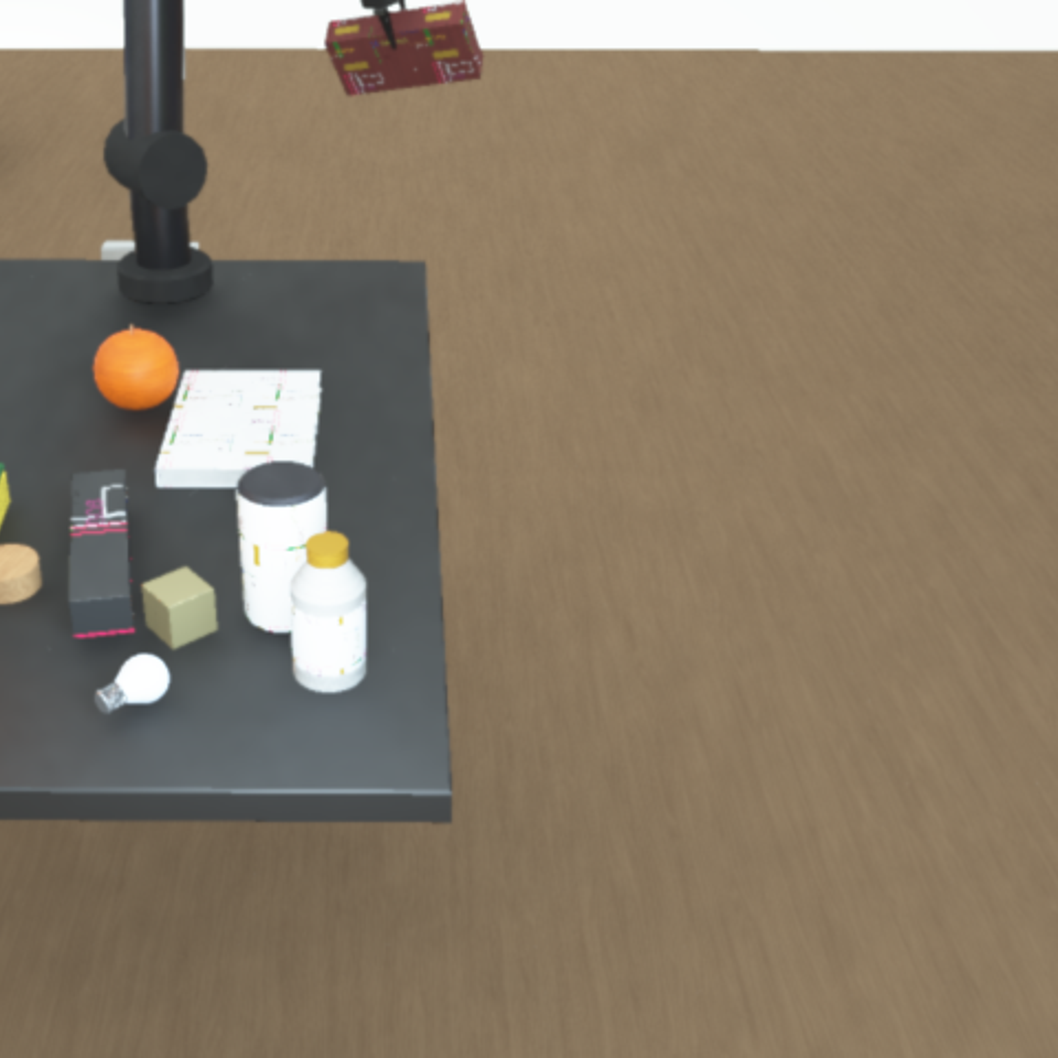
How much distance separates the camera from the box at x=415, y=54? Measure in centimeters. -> approx. 167 centimeters
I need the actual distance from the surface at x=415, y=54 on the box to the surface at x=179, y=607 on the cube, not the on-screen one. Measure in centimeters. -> approx. 93.7 centimeters
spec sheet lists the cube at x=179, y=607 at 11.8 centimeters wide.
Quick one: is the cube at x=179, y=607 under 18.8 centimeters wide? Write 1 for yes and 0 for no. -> 1
